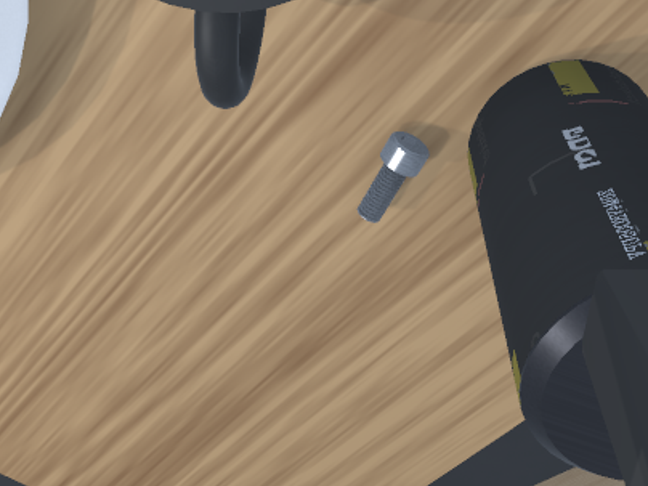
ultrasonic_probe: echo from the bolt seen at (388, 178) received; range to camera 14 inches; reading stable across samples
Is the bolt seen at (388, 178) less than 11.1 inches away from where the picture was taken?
no

